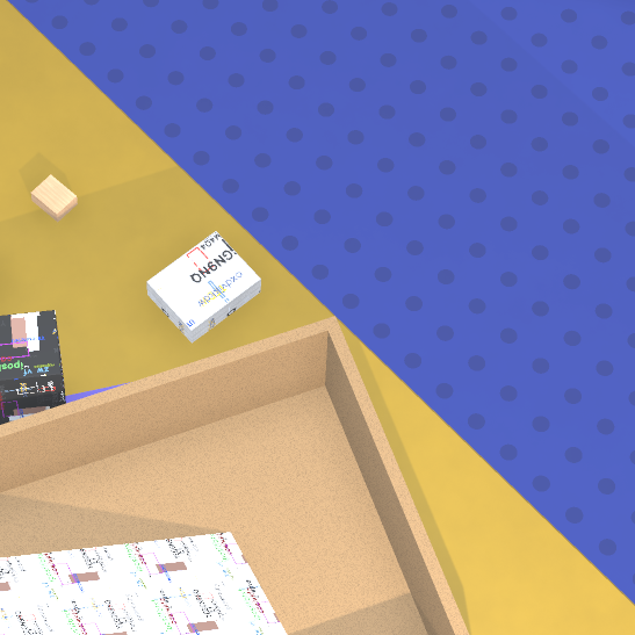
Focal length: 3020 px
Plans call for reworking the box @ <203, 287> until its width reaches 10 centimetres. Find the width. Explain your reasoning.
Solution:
Depth ≈ 286.4 cm
Edges: (166, 314), (241, 258)
Apparent size = √((241 - 166)² + (314 - 258)²) = 94 px
Actual size = depth · apparent size / focal length = 286.4 · 94 / 3020 = 8.9 cm
